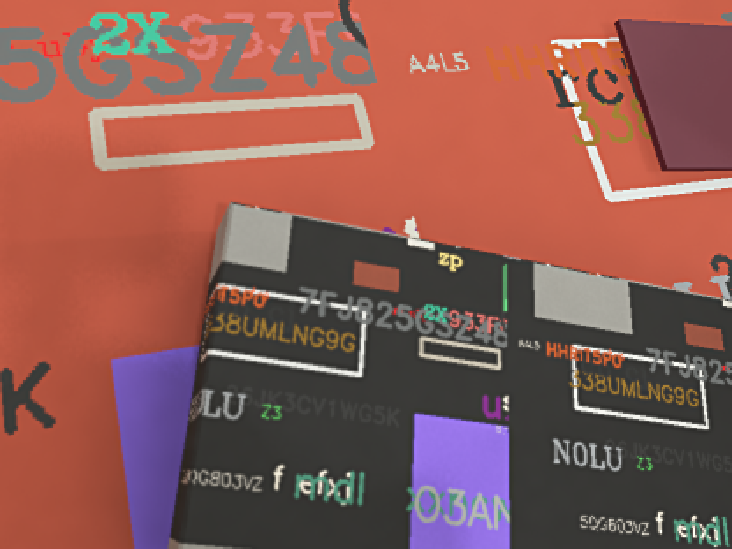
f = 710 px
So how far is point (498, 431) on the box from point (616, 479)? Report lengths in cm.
Roughly 3 cm.
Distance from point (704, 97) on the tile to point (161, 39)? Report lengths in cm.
Roughly 18 cm.
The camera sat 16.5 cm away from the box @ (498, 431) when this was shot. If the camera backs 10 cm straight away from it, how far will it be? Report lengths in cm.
26.5 cm.
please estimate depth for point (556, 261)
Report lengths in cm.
Roughly 21 cm.
